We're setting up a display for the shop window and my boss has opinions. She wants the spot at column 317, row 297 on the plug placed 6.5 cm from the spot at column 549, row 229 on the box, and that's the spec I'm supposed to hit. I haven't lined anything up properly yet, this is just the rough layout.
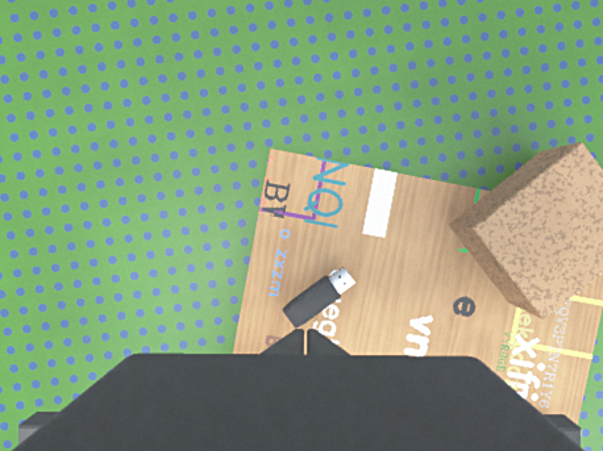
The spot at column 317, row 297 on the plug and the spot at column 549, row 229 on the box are 13.6 cm apart.
